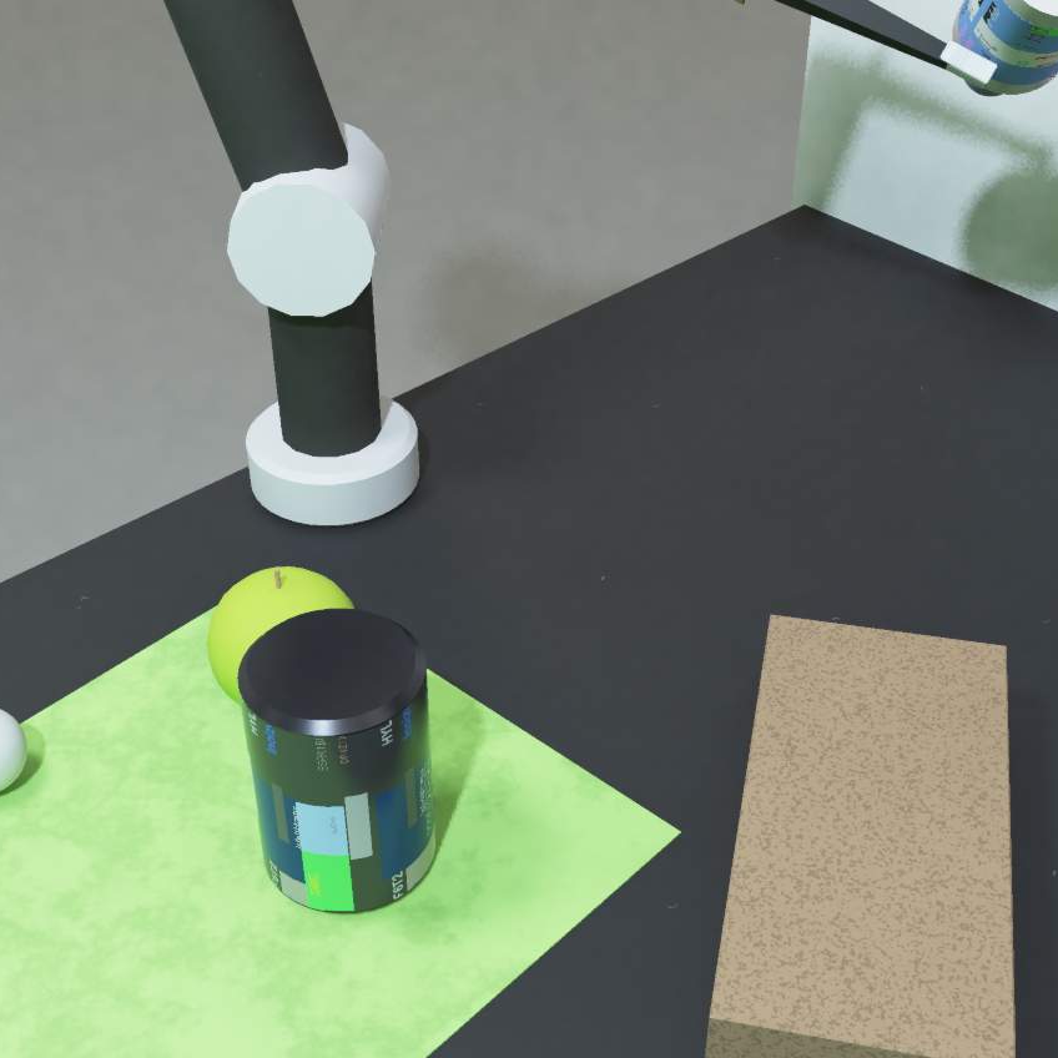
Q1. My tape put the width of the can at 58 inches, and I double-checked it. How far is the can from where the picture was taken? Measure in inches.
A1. Approximately 24.5 inches.

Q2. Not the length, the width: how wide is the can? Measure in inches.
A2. That 58 inches doesn't fit this picture. I'd estimate 2.8 inches.

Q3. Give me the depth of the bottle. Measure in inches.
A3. Approximately 27.7 inches.

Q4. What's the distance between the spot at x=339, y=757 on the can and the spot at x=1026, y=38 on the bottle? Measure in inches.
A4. Approximately 16.6 inches.

